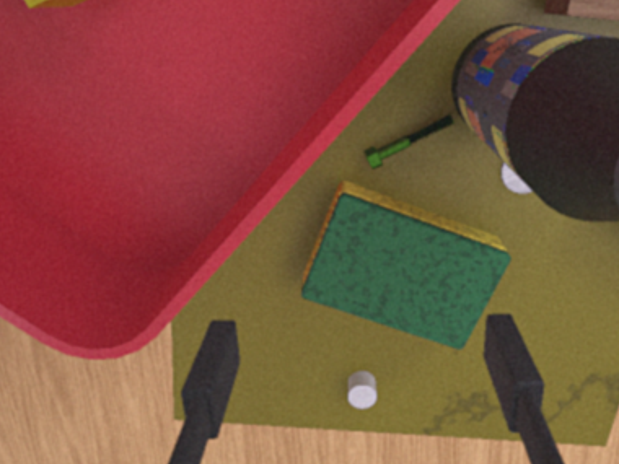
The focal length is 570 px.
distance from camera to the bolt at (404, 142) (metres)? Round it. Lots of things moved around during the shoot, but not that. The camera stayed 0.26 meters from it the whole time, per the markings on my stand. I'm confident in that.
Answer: The depth is 0.26 meters.
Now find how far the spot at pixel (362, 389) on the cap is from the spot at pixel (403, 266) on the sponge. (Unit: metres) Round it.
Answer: Straight line: 0.08 meters.
